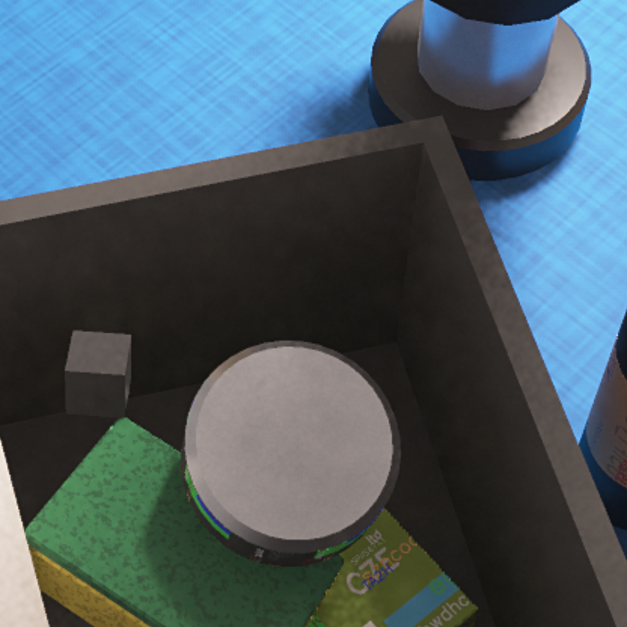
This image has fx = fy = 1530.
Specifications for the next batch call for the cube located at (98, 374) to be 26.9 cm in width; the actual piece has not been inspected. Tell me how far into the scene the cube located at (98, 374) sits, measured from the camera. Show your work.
True size ≈ 2.7 cm
Endpoints: (65, 371), (129, 376)
Apparent size = √((129 − 65)² + (376 − 371)²) = 64 px
Depth = focal length × true size ÷ apparent size = 1530 × 2.7 ÷ 64 = 64.5 cm
